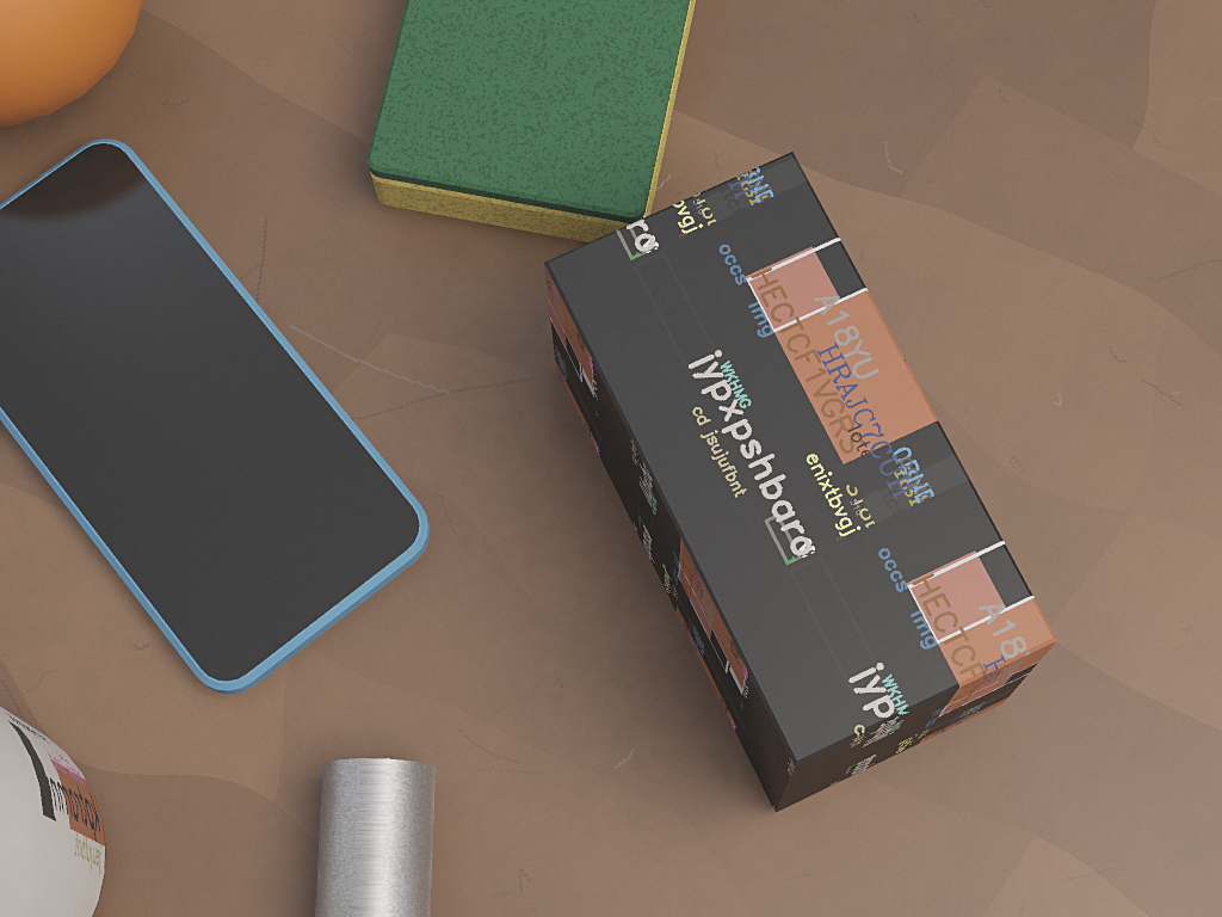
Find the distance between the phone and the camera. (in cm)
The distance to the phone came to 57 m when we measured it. It looks closer to 56.9 cm, so I'd double-check that 57 m.
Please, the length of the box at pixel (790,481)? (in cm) About 13.9 cm, I think.
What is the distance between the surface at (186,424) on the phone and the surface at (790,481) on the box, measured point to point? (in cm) About 16.6 cm, straight-line.
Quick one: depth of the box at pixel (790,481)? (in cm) Maybe 49.2 cm.
